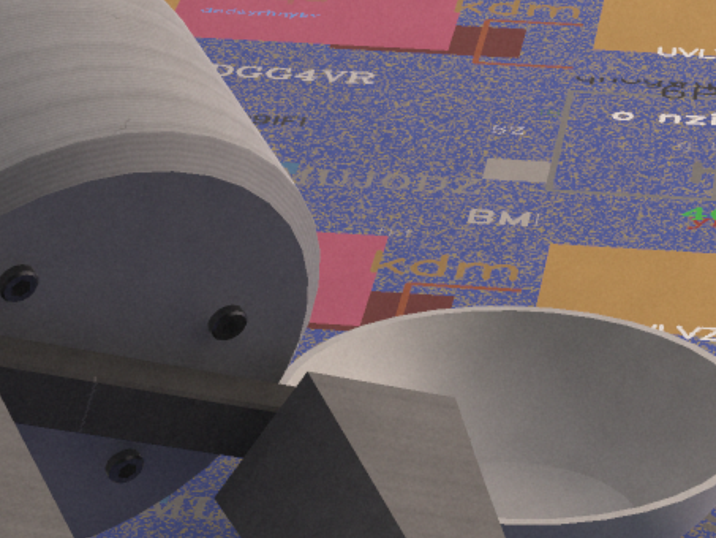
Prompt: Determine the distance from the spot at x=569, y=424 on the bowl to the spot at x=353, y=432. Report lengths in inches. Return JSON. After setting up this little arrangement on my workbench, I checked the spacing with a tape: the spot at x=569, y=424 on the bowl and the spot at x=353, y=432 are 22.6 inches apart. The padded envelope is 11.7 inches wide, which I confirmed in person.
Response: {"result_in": 22.6}

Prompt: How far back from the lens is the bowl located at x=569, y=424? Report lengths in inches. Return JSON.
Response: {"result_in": 40.5}

